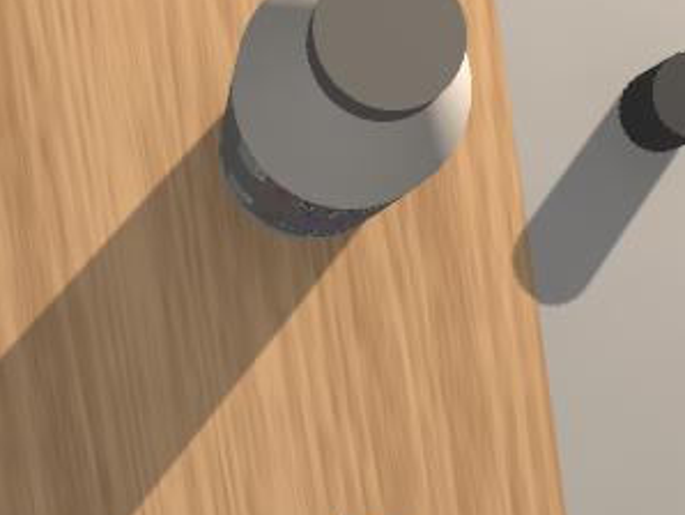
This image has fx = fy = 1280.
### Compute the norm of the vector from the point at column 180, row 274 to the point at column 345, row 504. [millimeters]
About 88mm

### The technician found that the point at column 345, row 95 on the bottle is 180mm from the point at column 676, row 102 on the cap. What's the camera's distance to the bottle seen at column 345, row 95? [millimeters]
About 255mm

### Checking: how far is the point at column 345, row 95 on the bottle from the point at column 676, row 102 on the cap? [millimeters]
180mm

